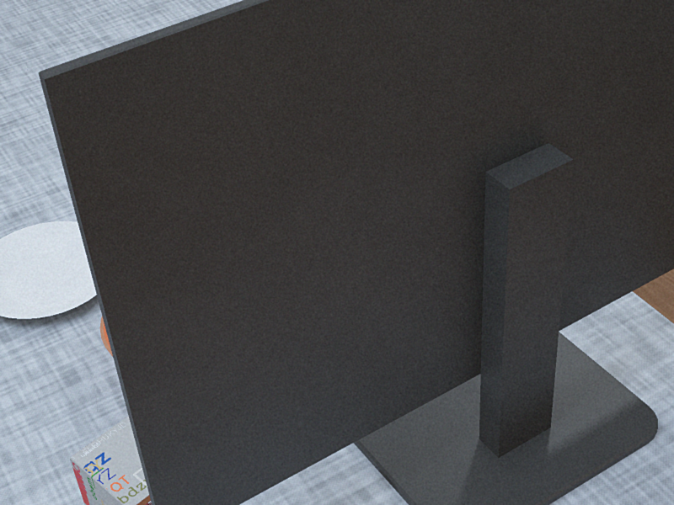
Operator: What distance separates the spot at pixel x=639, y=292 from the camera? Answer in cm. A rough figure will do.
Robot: About 221 cm
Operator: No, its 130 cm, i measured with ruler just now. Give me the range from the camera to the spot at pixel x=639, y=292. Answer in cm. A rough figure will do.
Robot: 130 cm
